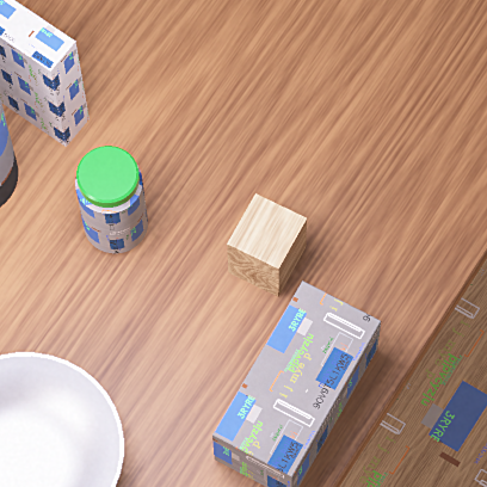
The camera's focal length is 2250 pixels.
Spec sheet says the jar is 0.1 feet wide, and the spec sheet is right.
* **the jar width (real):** 0.1 feet
